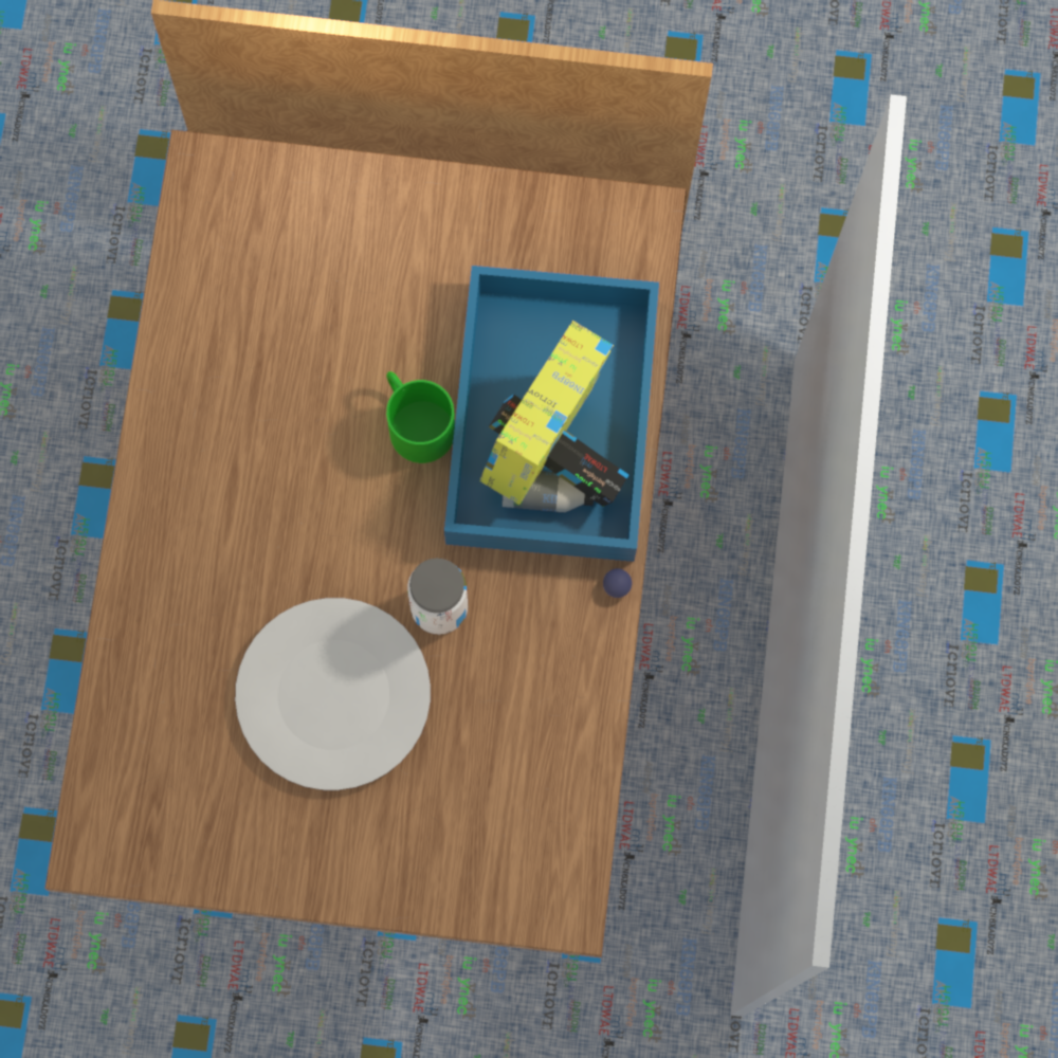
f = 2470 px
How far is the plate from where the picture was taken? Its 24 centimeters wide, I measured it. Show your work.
Real span = 24.0 cm (your figure)
Edge pixels: (236, 693), (429, 693)
Apparent span = 429 - 236 = 193 px
Distance from the camera = focal length * real span / apparent span = 2470 * 24.0 / 193 = 307.2 cm
